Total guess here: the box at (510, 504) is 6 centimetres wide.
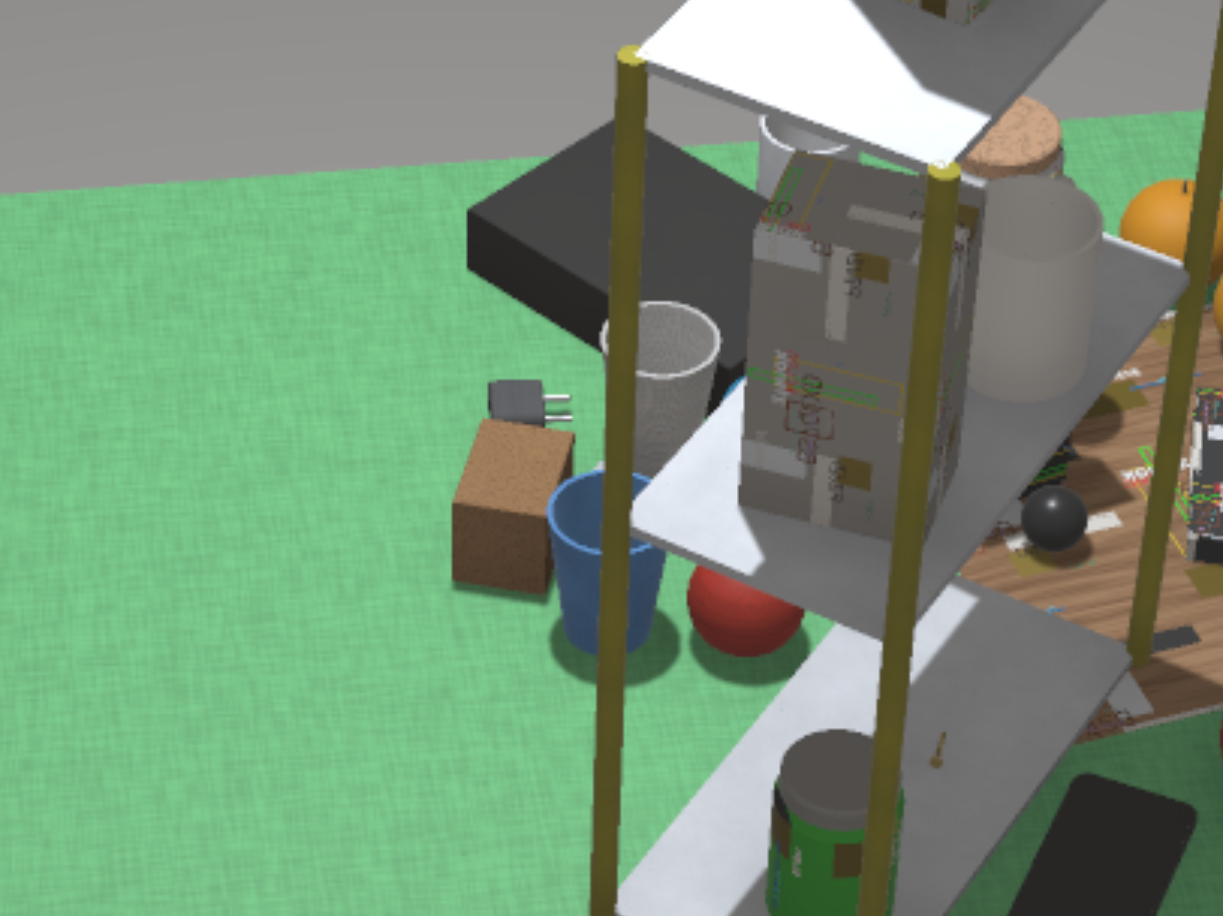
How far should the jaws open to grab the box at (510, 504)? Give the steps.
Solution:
Distance ≈ 240.7 cm
Edges: (457, 497), (546, 511)
Span in pixels = sqrt((546 - 457)^2 + (511 - 497)^2) = 90 px
Focal length ≈ 4160 px
Physical span = distance * span in pixels / focal length = 240.7 * 90 / 4160 = 5.2 cm
